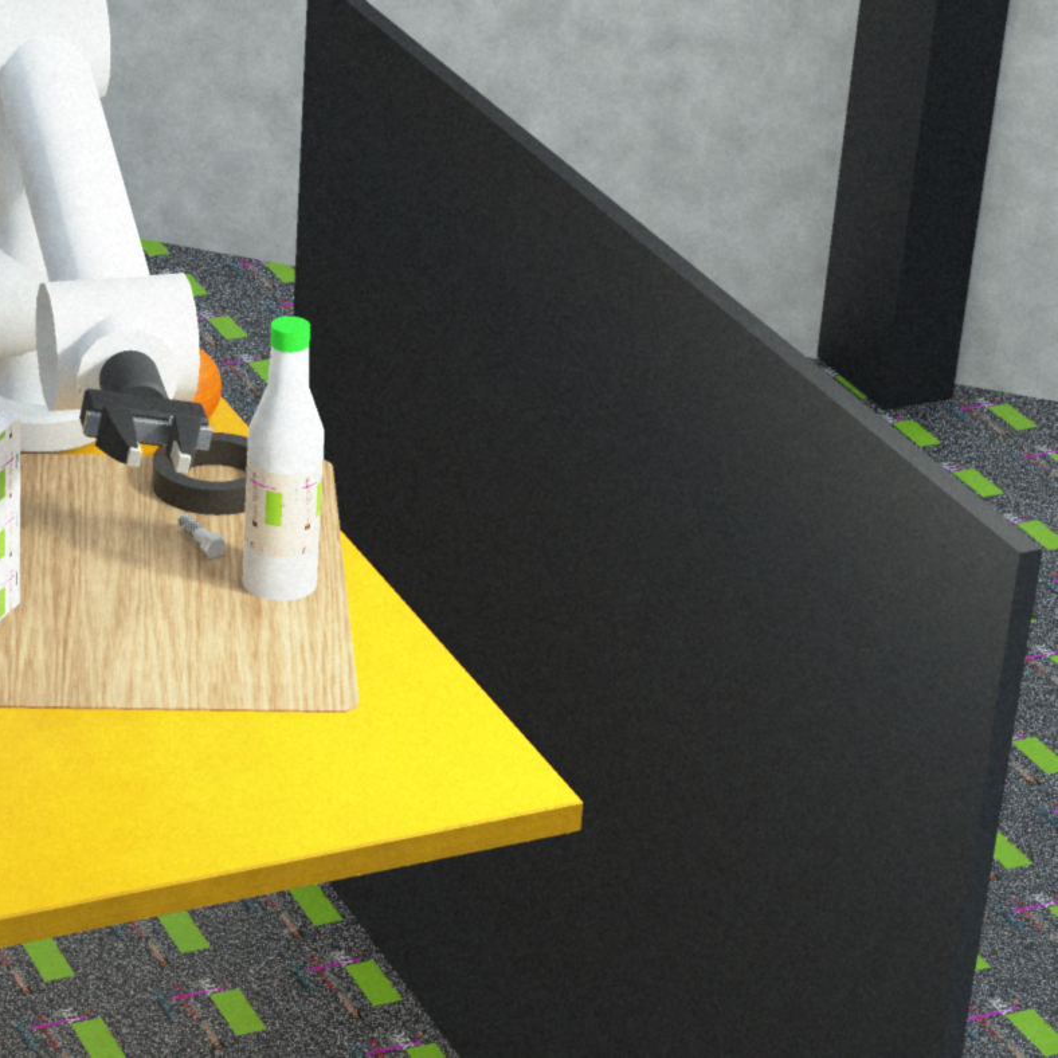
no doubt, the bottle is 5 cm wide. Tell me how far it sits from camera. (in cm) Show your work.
True size ≈ 5.0 cm (as stated)
Opposite edges: (247, 457), (320, 460)
Size in the image = √((320 − 247)² + (460 − 457)²) = 73 px
Focal length ≈ 3570 px
Distance from the camera = focal length × true size ÷ size in the image = 3570 × 5.0 ÷ 73 = 244.5 cm
